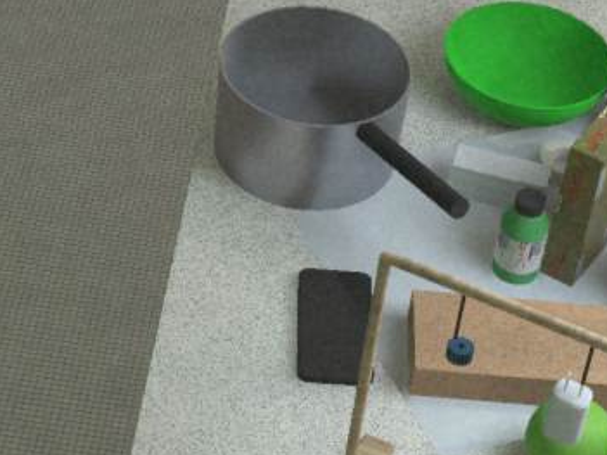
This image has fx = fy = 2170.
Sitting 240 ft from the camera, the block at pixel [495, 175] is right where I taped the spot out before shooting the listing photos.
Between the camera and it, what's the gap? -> 240 ft can't be right. It looks like about 7.4 ft.
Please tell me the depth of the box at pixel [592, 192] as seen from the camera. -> 6.9 ft
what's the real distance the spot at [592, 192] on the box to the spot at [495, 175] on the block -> 0.5 ft
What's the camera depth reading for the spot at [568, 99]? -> 7.9 ft
